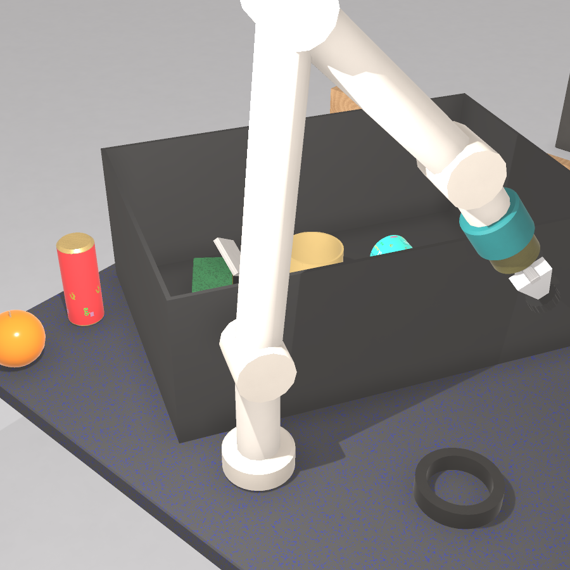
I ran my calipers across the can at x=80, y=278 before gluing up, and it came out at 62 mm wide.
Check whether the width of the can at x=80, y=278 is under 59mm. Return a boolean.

False

